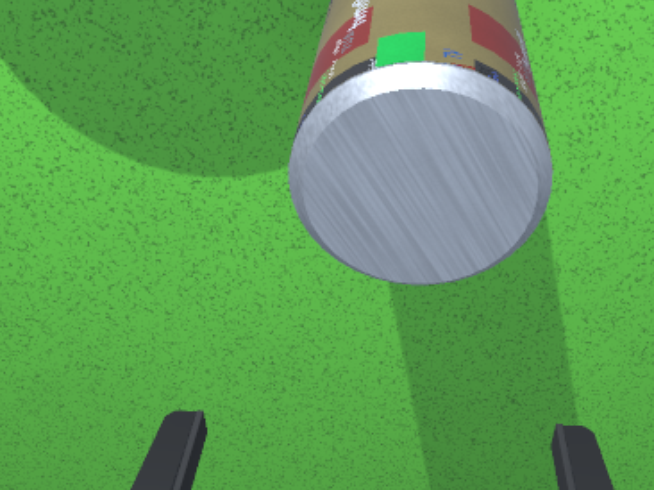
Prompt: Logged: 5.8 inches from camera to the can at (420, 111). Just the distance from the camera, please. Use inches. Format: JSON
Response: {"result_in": 5.8}

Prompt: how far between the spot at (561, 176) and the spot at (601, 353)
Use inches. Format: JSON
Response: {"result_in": 3.9}

